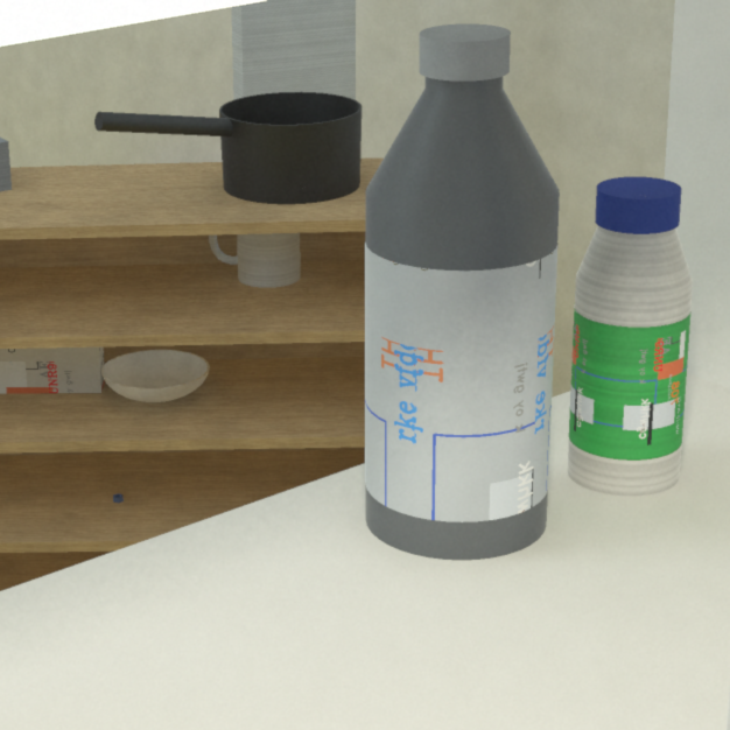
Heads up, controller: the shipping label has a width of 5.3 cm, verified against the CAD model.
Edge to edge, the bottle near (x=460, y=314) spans 6.4 cm.
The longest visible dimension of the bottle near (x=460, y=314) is 18.5 cm.
